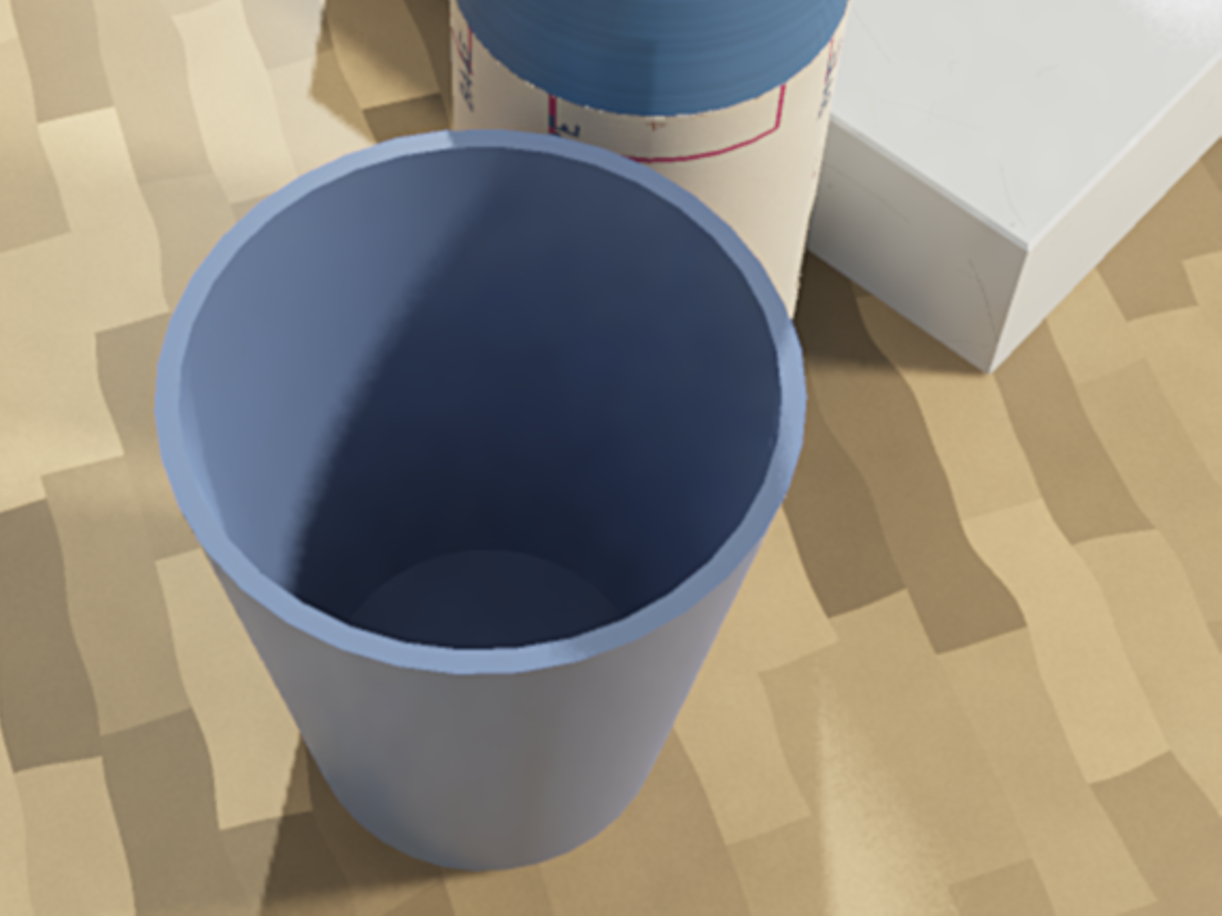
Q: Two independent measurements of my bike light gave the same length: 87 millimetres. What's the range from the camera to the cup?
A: 362 millimetres.
